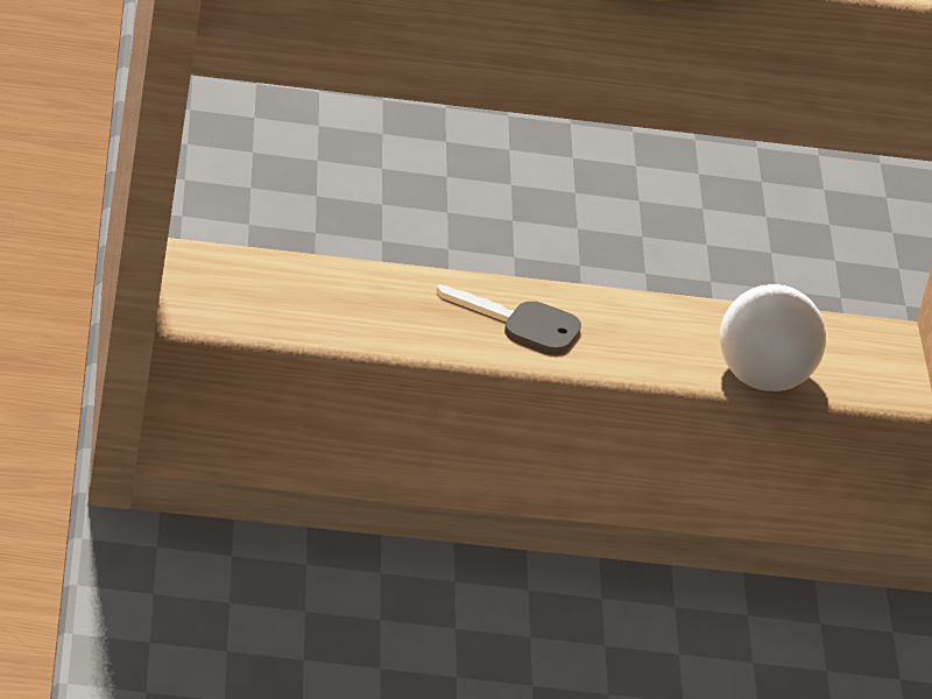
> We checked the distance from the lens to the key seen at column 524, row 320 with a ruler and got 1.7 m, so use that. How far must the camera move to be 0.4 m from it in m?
1.3 m
